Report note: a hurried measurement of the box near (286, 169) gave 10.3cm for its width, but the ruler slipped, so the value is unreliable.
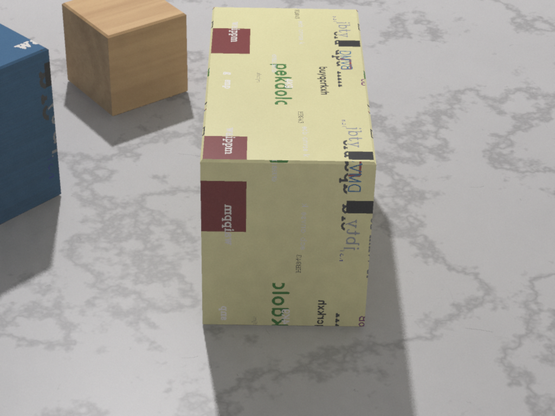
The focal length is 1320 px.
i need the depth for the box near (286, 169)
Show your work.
Physical span ≈ 6.0 cm
Endpoints: (200, 165), (375, 168)
Span in the image = √((375 - 200)² + (168 - 165)²) = 175 px
Distance from the camera = focal length × physical span / span in the image = 1320 × 6.0 / 175 = 45.3 cm
